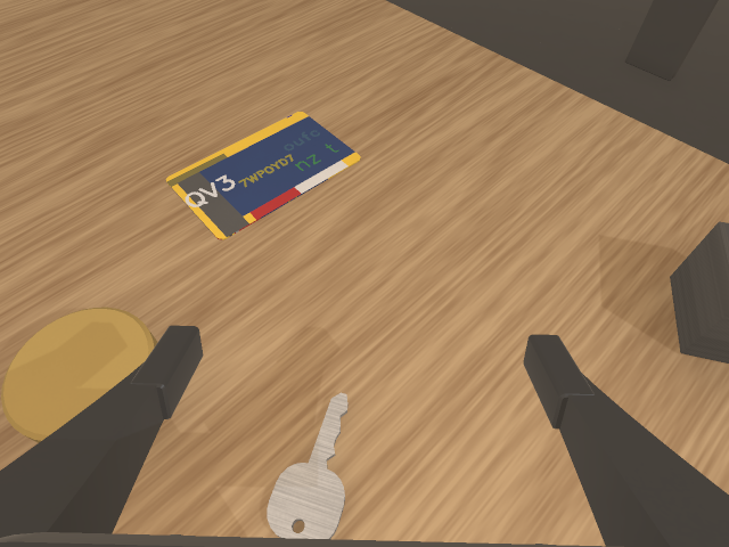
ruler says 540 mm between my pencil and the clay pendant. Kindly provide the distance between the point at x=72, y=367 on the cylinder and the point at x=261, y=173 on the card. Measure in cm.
It's about 12.7 cm.
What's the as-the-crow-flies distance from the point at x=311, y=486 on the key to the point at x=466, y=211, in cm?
The distance is about 14 cm.
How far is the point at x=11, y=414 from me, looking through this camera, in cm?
I'd say 14.7 cm.
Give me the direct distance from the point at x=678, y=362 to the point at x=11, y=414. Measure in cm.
23.1 cm
